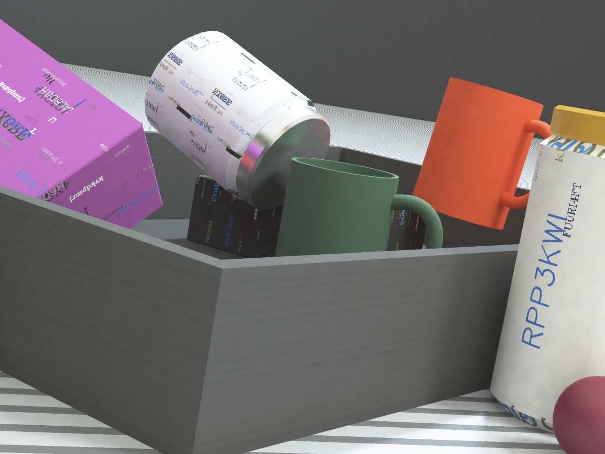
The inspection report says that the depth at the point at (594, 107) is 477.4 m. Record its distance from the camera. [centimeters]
That 477.4 m doesn't fit this picture. I'd estimate 477.4cm.
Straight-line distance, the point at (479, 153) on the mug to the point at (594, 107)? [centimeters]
412.1cm or so.
